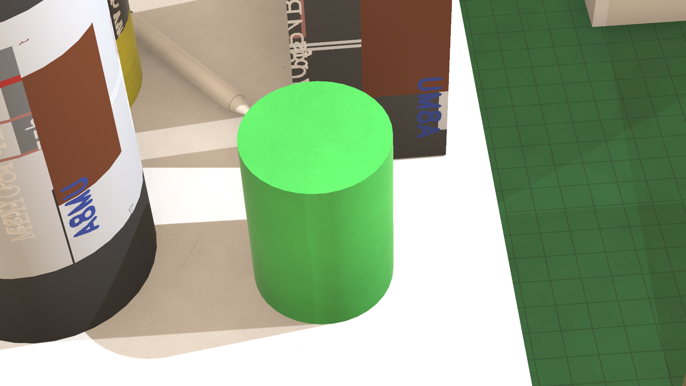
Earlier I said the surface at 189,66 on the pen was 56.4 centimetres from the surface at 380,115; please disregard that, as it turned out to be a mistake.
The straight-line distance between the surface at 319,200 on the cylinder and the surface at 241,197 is 10.3 centimetres.
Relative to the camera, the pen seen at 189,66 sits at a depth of 59.3 centimetres.
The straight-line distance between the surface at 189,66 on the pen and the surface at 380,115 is 14.6 centimetres.
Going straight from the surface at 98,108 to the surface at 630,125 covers 126.5 centimetres.
